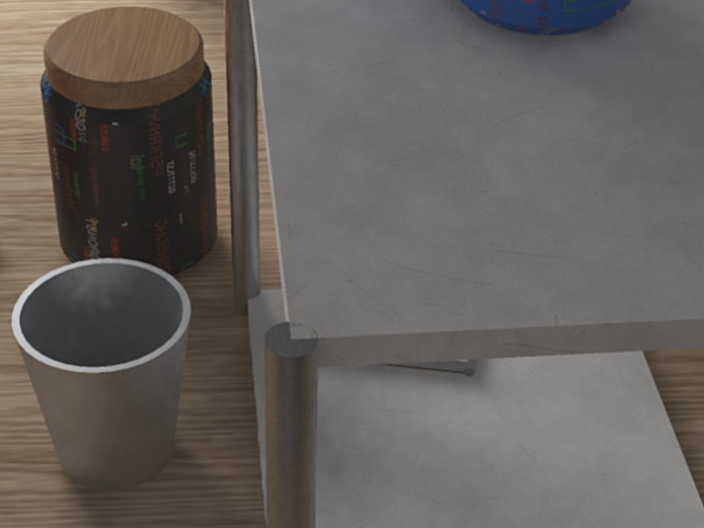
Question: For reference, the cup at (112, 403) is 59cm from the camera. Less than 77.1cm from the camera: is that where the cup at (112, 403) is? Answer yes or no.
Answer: yes

